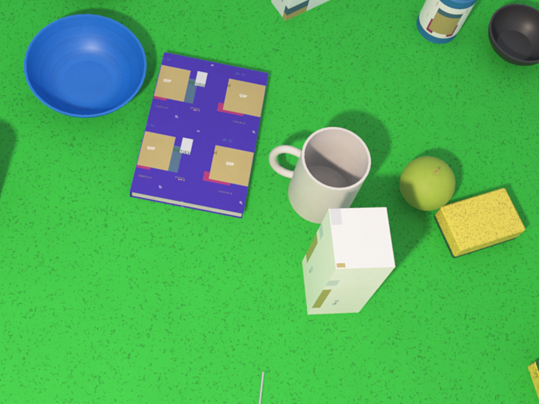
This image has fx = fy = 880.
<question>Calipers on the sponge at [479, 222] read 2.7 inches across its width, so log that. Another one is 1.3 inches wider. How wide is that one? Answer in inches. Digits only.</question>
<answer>4</answer>
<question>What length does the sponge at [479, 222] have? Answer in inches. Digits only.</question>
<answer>4.1</answer>
